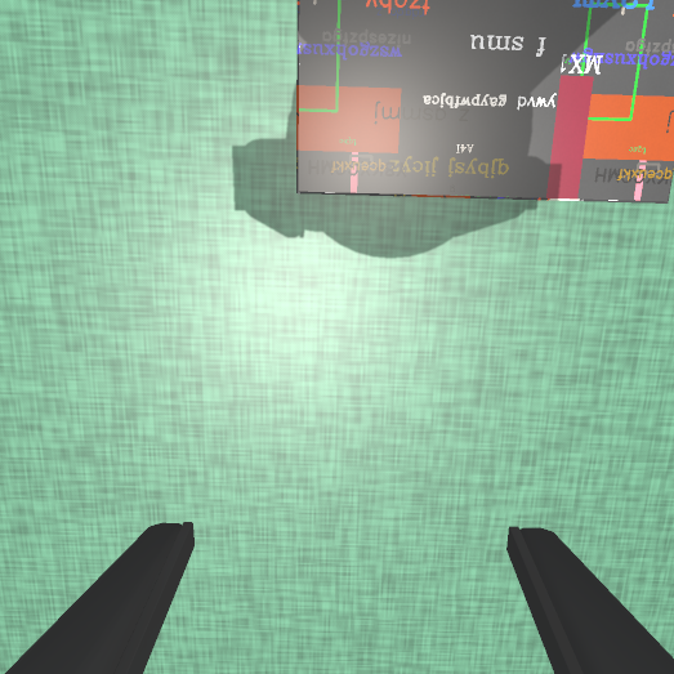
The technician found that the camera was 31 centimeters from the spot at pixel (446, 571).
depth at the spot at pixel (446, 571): 31 centimeters
